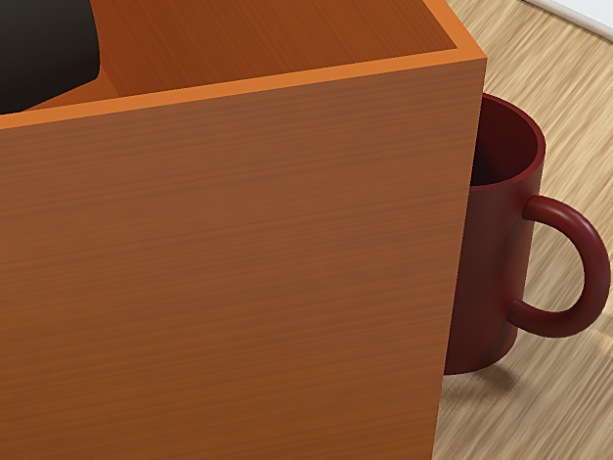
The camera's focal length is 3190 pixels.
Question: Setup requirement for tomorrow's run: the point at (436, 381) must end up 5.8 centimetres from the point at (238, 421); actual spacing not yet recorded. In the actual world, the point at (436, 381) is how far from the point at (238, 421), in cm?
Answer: 7.1

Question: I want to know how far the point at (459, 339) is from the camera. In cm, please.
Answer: 120.7

